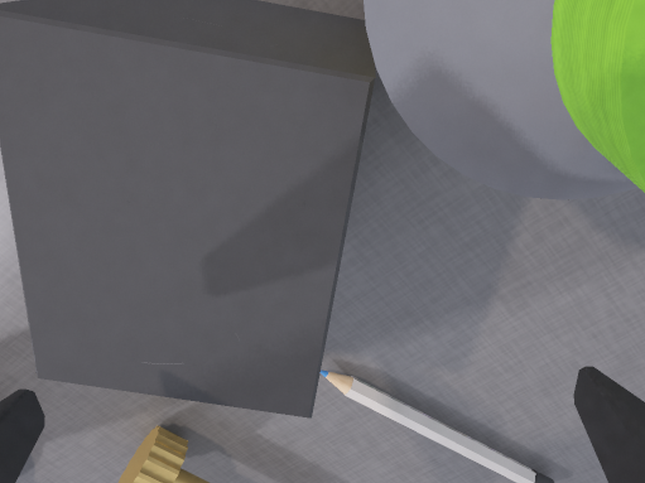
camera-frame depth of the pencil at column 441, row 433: 0.23 m
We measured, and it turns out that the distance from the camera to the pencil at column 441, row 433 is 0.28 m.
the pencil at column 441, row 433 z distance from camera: 0.28 m
